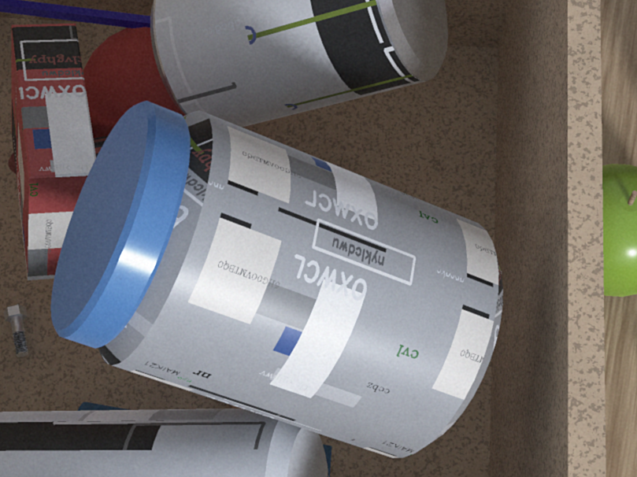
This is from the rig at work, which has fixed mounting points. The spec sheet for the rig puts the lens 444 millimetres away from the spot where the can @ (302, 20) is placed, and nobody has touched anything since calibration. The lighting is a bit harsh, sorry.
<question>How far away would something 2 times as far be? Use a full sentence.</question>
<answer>That comes to 888 millimetres.</answer>
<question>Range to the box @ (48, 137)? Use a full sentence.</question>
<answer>Seen from the camera, the box @ (48, 137) lies at a depth of 445 millimetres.</answer>
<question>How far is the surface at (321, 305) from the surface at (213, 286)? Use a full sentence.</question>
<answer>Between the surface at (321, 305) and the surface at (213, 286), the distance is 27 millimetres.</answer>
